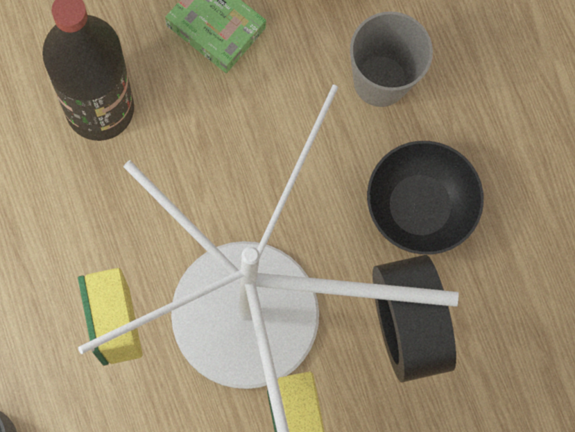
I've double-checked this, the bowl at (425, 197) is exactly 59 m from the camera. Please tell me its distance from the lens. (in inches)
It looks closer to 58.7 inches, so I'd double-check that 59 m.
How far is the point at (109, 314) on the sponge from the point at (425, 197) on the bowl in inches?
around 18.8 inches
